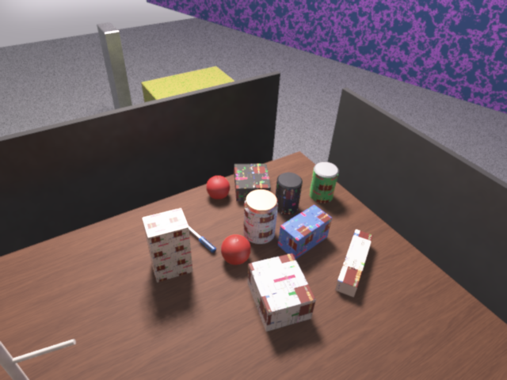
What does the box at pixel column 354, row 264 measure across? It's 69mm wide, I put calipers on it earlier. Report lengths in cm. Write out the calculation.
Physical size = 6.9 cm (as stated)
So the width is 6.9 cm.
